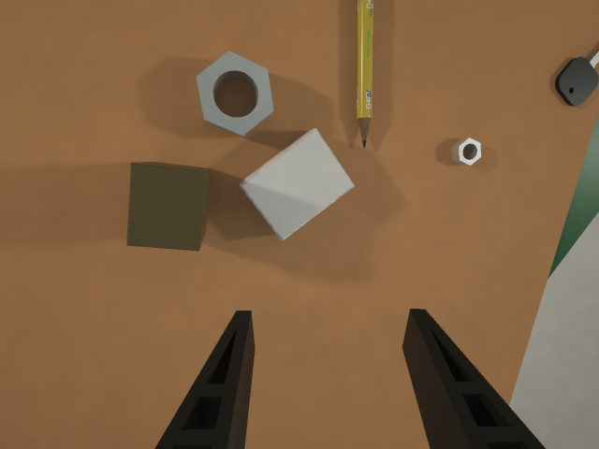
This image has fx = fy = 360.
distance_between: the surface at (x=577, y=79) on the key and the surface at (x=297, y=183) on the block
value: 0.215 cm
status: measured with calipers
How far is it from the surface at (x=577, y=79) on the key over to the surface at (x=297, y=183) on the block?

About 0.215 m, going by the photo. Is 0.215 cm a typo?

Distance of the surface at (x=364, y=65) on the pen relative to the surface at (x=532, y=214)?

0.169 m or so.

